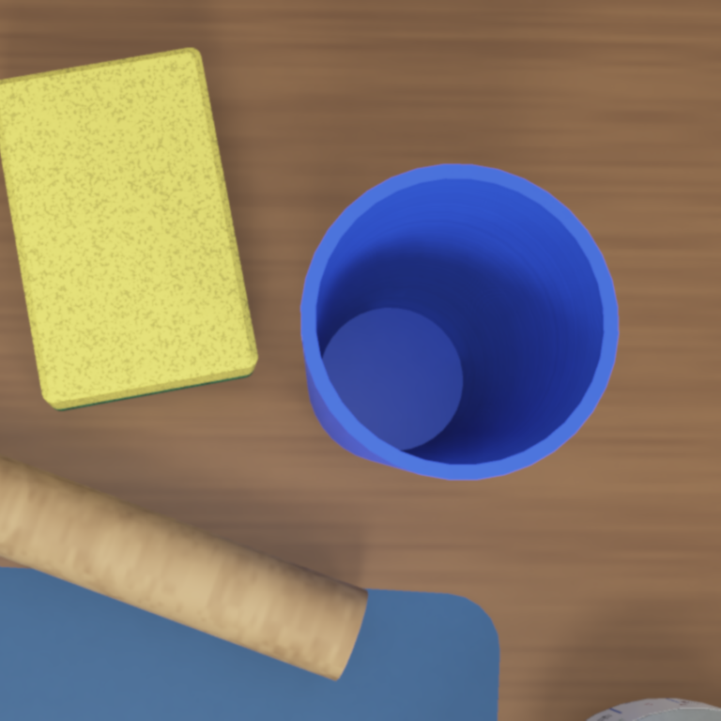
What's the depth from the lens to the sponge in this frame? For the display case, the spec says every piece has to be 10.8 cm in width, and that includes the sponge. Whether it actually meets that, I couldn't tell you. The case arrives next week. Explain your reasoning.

Actual span ≈ 5.6 cm
Edges: (17, 248), (229, 210)
Span in the image = √((229 − 17)² + (248 − 210)²) = 215 px
Focal length ≈ 1520 px
Distance from the camera = focal length × actual span / span in the image = 1520 × 5.6 / 215 = 39.6 cm
